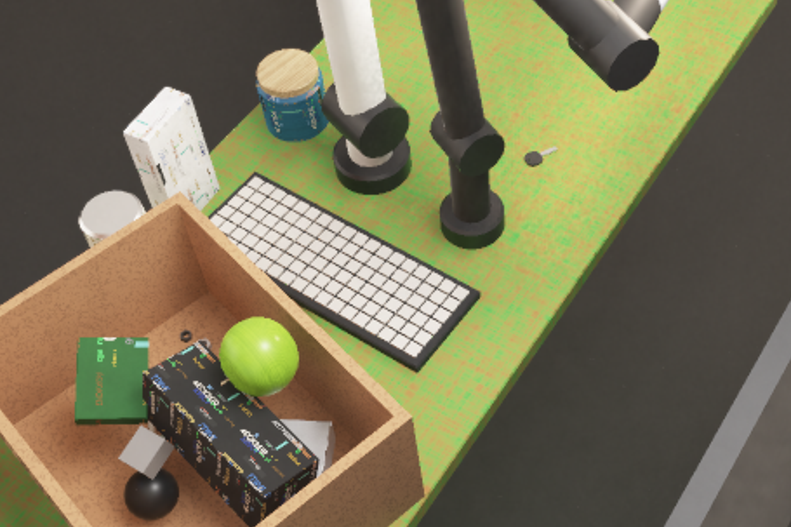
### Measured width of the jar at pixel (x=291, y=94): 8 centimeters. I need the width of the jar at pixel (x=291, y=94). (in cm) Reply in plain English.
8 centimeters

